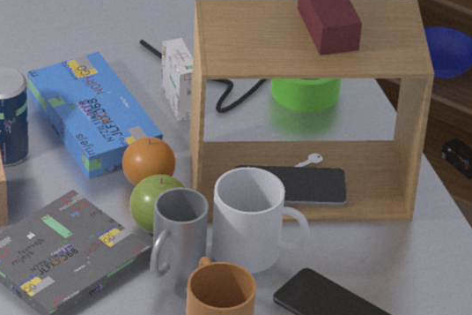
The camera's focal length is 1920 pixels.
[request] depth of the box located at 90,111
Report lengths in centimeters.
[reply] The camera is separated from the box located at 90,111 by 259 cm.
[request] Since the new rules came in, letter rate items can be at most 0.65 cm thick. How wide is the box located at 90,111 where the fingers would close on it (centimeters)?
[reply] The box located at 90,111 has a width of 12 cm.
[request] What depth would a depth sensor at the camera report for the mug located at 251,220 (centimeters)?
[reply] The depth of the mug located at 251,220 is 236 cm.
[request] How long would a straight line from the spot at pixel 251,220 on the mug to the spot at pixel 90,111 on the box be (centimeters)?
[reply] Measured in 3D, the distance from the spot at pixel 251,220 on the mug to the spot at pixel 90,111 on the box is 34 cm.
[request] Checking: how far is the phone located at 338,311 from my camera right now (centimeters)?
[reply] The camera is separated from the phone located at 338,311 by 236 cm.
